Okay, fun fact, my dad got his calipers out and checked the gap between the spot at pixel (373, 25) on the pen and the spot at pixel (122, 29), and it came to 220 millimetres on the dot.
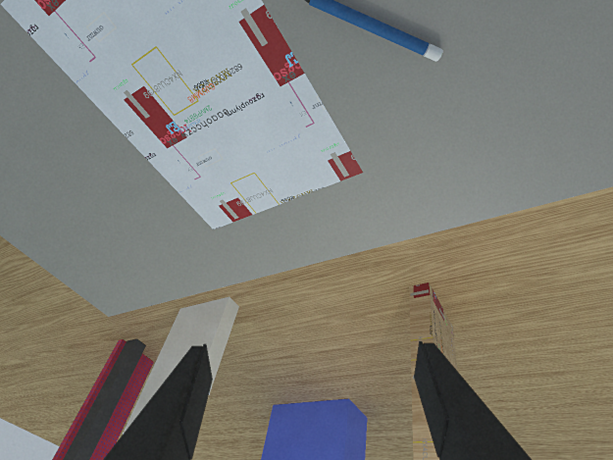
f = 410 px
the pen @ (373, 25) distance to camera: 316 millimetres.
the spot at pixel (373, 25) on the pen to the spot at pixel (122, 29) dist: 220 millimetres.
